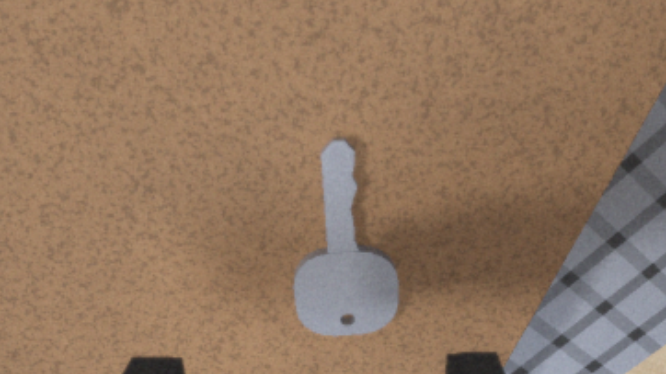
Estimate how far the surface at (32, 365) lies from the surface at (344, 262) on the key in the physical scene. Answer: 3.6 inches.
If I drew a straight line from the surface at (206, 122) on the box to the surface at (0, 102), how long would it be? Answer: 1.7 inches.
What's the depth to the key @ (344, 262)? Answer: 6.3 inches.
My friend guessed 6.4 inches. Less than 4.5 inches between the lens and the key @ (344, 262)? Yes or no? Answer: No.
